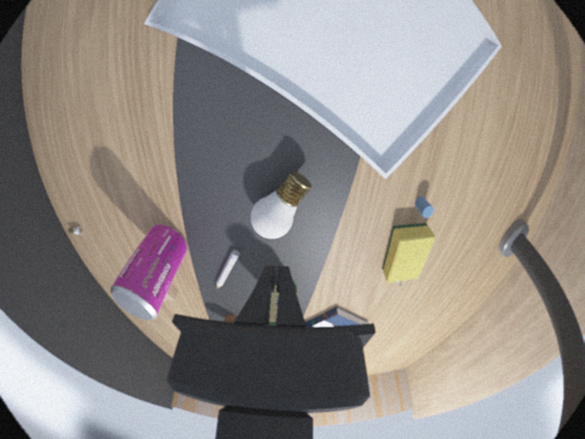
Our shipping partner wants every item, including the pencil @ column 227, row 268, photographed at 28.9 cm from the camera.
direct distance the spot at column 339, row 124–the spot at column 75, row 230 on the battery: 49.7 cm
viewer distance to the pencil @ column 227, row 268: 29.7 cm
